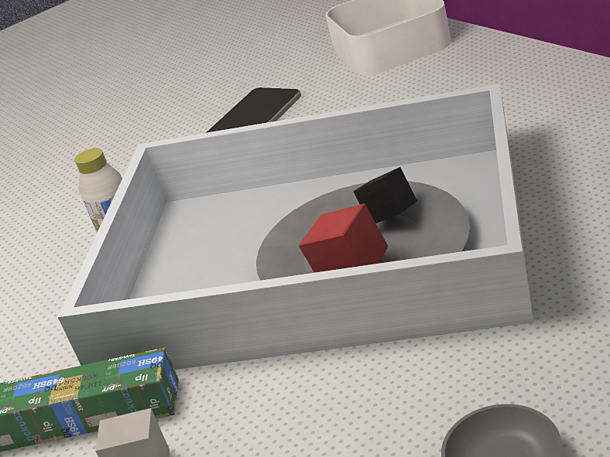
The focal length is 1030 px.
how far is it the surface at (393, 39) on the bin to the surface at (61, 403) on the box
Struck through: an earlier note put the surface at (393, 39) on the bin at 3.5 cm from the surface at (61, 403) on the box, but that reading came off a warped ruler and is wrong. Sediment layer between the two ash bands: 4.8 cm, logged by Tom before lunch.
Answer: 67 cm.
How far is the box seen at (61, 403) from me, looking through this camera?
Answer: 86 cm.
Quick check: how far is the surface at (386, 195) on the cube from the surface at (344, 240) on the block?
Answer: 9.8 cm.
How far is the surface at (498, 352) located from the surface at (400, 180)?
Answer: 23.1 cm.
